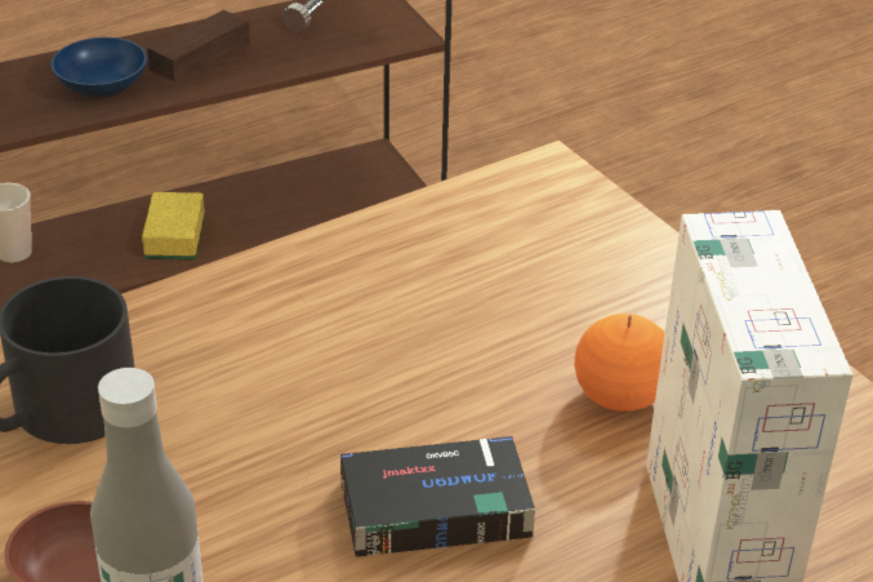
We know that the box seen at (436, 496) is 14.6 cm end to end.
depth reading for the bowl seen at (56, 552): 132.7 cm
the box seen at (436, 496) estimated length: 14.6 cm
